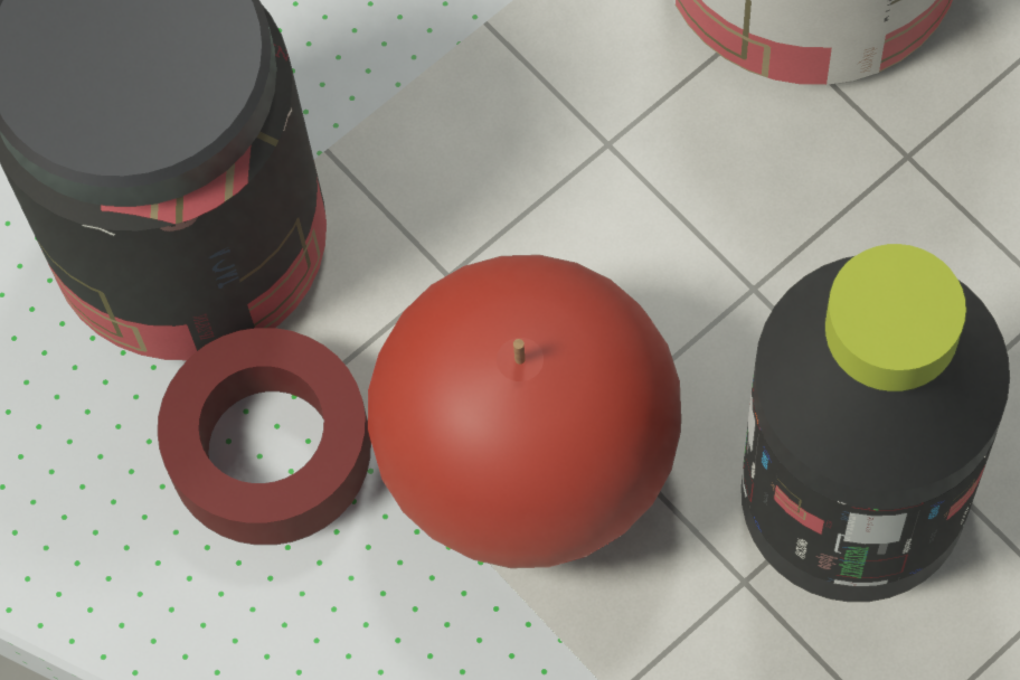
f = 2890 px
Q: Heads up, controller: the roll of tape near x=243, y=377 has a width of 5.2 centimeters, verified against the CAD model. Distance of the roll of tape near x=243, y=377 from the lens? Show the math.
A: Actual size: about 5.2 cm (as stated)
Edge pixels: (167, 469), (363, 404)
Size in pixels = sqrt((363 - 167)^2 + (469 - 404)^2) = 206 px
Depth = focal length * actual size / size in pixels = 2890 * 5.2 / 206 = 73.0 cm
